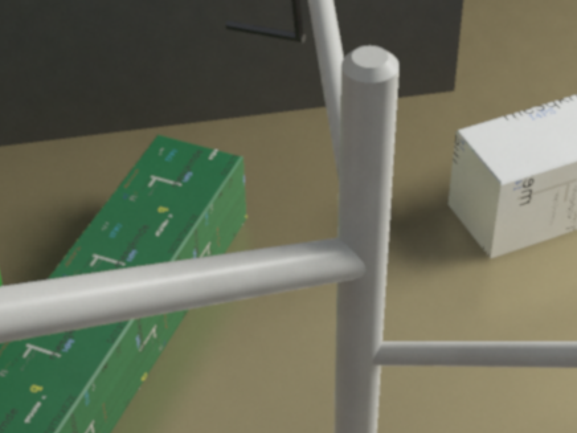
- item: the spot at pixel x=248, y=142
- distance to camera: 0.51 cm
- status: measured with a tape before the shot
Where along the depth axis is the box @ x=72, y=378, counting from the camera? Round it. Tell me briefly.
The box @ x=72, y=378 sits about 44 cm away.

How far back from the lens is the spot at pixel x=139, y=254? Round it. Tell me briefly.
The camera is 49 cm from the spot at pixel x=139, y=254.

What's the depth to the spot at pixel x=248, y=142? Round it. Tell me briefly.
Roughly 60 cm. The 0.51 cm figure must have the wrong number or unit.

